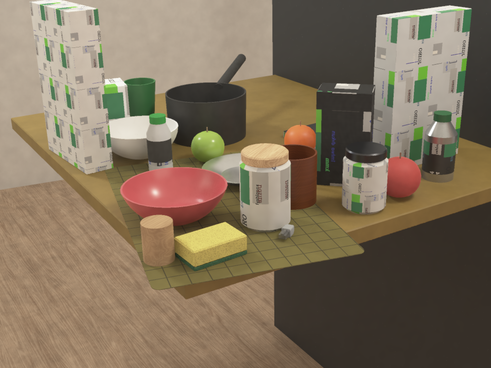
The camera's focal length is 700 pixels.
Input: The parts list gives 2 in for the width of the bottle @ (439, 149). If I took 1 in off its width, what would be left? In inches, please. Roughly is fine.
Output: 1
